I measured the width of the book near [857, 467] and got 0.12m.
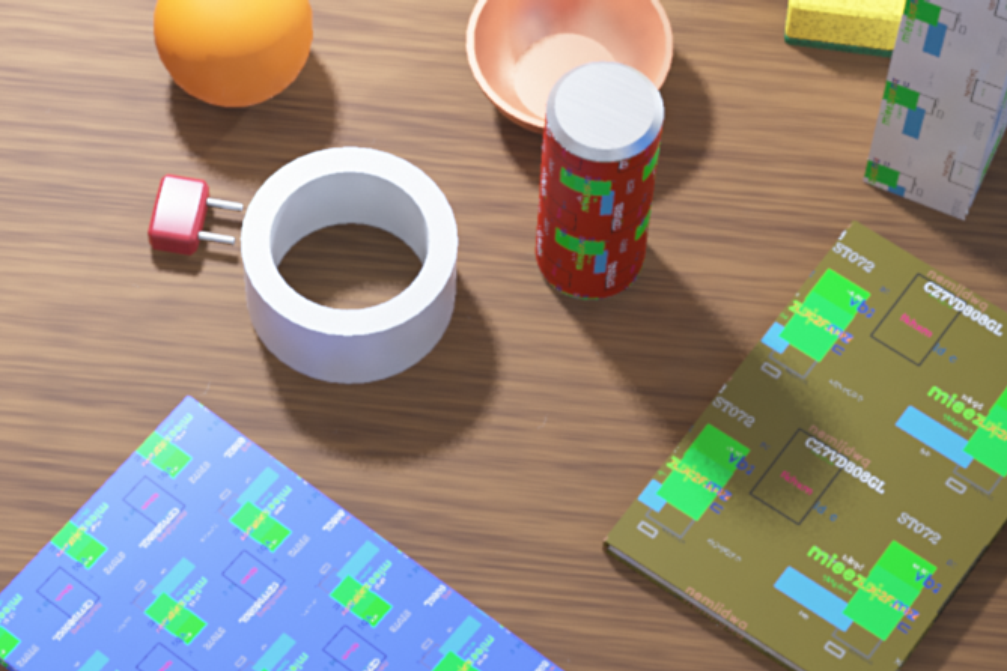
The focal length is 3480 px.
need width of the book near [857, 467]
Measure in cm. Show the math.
Actual span = 12.0 cm (from the question)
There's nothing to calculate: the width is 12.0 cm.
